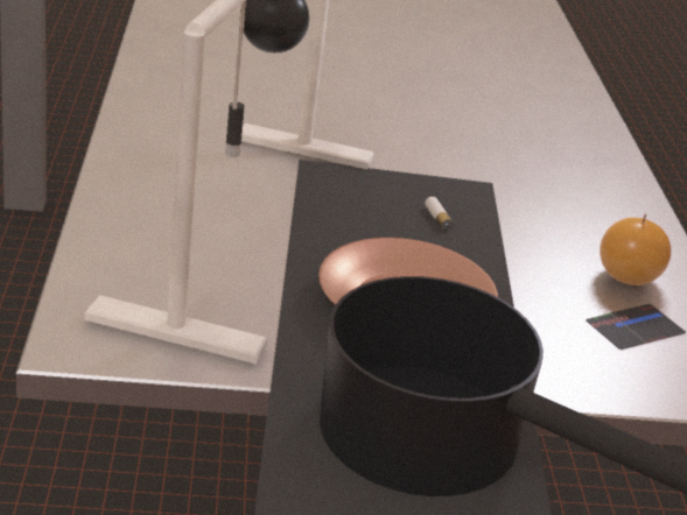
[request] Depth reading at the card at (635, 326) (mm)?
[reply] 1191
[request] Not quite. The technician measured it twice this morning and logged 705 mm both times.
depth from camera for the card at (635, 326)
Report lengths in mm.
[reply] 705
